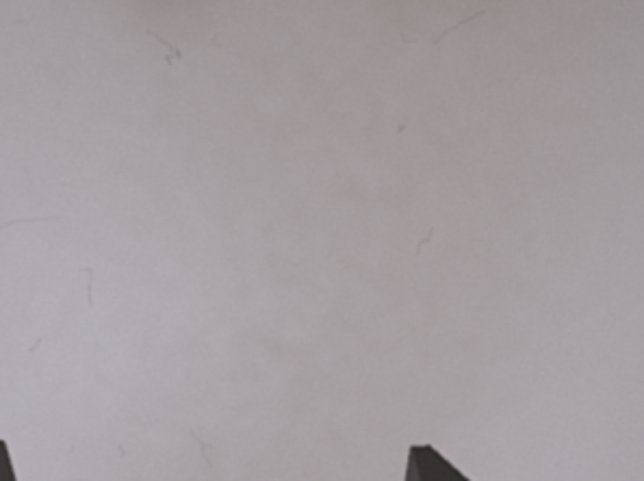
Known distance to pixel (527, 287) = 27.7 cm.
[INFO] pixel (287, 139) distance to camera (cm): 24.6
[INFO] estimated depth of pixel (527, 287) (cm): 27.7
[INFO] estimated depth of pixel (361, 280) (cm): 26.9
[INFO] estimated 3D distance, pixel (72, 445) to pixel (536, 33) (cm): 25.3
